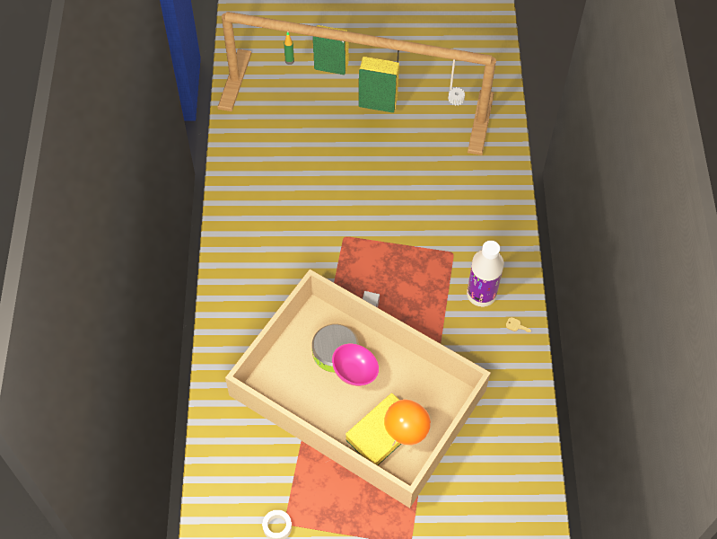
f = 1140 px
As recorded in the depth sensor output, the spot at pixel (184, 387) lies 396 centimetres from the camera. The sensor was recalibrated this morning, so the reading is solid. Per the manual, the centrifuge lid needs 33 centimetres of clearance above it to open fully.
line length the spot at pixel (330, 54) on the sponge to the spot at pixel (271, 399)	93 centimetres
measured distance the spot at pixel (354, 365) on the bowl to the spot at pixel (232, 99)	89 centimetres
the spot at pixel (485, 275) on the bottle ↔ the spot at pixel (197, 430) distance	77 centimetres
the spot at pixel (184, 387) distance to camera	396 centimetres
